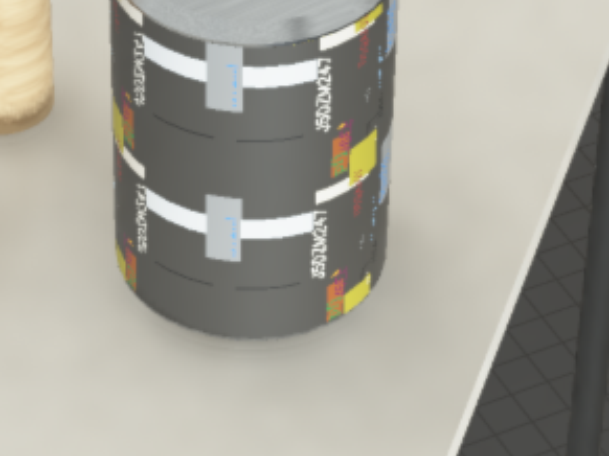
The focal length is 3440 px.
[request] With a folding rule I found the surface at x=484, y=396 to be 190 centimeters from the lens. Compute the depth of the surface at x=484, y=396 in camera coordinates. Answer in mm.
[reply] 1900 mm
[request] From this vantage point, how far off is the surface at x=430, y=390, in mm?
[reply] about 1007 mm
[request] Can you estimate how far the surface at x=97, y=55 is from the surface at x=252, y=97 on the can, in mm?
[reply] about 176 mm
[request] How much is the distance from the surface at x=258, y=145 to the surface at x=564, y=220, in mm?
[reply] about 1058 mm
